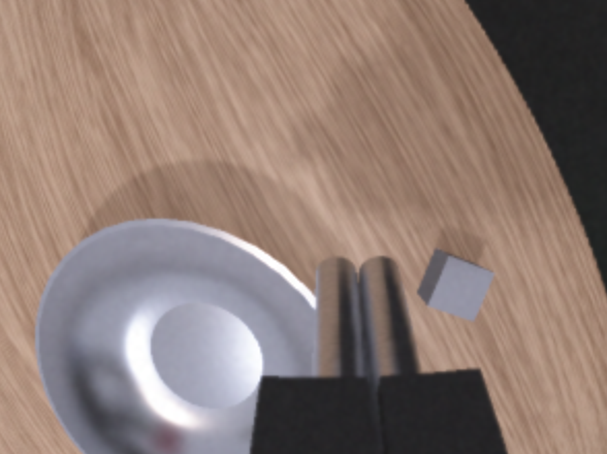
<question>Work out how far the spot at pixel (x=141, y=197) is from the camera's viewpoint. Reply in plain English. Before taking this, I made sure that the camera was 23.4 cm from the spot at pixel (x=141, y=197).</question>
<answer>Relative to the camera, the spot at pixel (x=141, y=197) sits at a depth of 23.4 cm.</answer>
